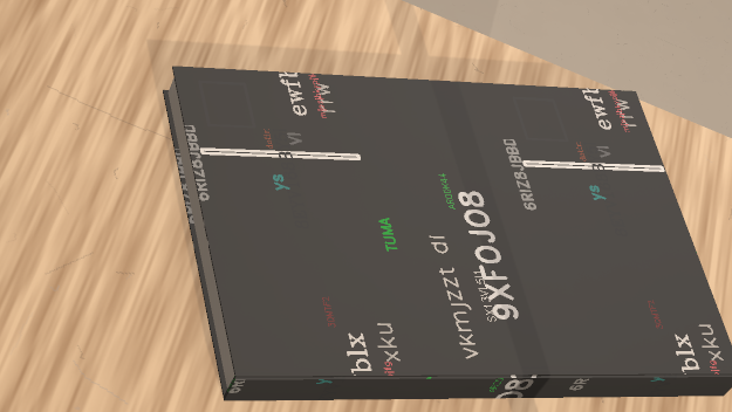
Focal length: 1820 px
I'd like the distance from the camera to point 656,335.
About 0.797 m.
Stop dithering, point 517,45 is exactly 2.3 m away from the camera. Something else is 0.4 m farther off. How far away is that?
2.7 m.
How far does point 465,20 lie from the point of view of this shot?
About 2.295 m.
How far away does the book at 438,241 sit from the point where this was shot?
About 0.787 m.
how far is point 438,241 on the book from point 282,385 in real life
About 0.108 m.
